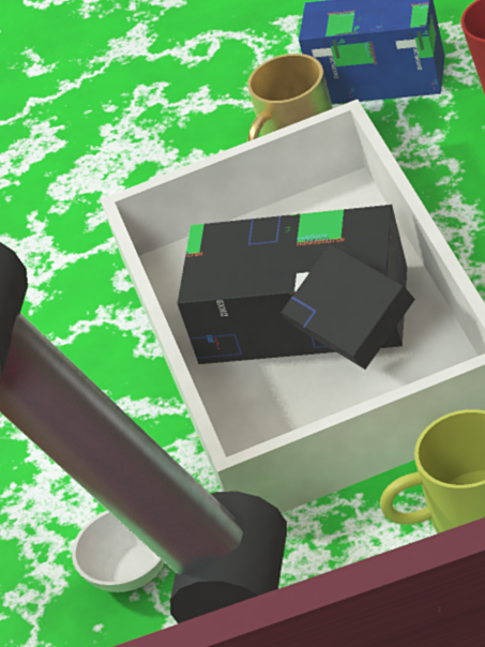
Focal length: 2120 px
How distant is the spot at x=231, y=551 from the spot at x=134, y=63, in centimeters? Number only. 87.4
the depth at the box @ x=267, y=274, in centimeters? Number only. 184.1
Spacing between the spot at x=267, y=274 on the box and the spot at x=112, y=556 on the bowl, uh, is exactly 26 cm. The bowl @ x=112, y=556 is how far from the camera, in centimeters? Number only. 162.9
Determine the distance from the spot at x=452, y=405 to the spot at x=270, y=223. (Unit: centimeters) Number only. 24.4
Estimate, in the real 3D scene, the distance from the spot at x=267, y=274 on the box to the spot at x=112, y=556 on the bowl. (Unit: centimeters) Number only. 26
